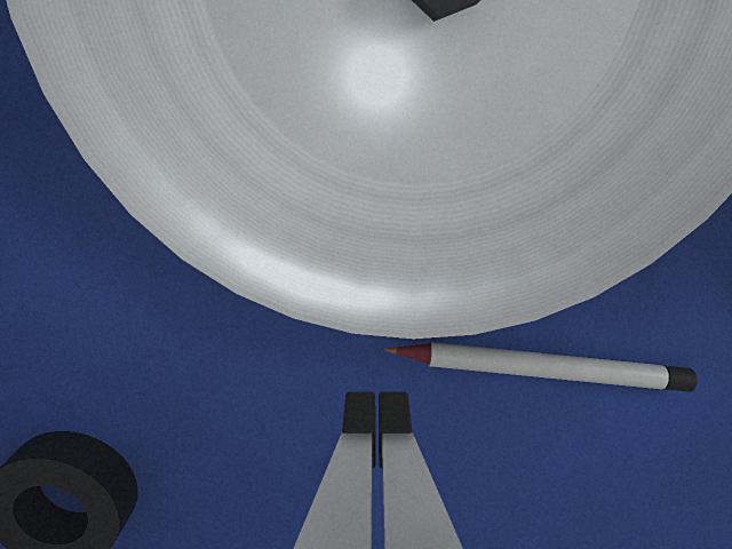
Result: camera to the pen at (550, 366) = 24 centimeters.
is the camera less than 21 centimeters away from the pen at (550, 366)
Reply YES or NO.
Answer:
NO.
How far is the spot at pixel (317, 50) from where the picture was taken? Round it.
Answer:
20 centimeters.
